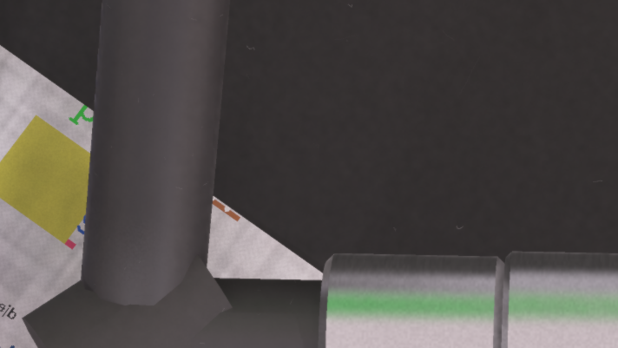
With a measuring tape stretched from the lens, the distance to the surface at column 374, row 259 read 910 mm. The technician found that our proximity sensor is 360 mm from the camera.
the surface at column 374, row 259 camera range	910 mm
